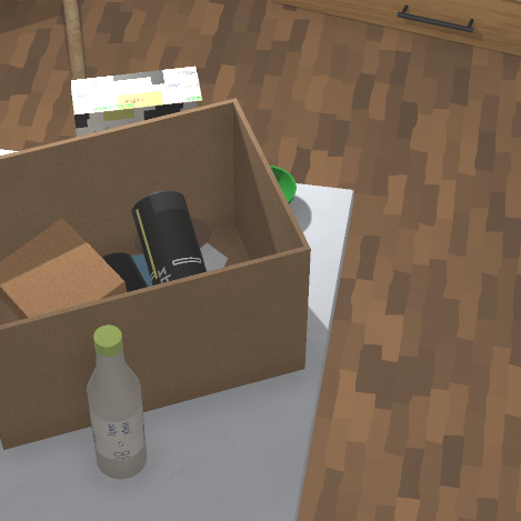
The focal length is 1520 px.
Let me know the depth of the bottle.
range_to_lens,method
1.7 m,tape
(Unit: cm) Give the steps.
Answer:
Distance from the camera ≈ 170.0 cm (as stated)
There's nothing to calculate: the depth is 170.0 cm.
